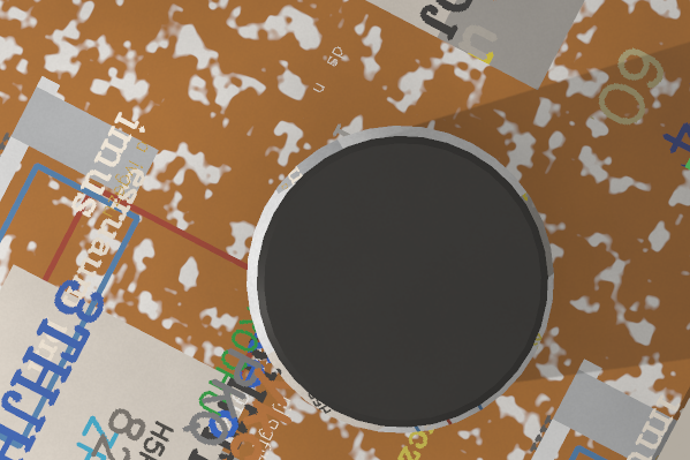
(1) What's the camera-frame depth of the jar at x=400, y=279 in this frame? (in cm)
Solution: 58.1 centimeters.
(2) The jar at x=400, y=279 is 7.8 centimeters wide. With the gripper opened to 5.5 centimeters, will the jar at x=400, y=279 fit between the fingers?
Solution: No.
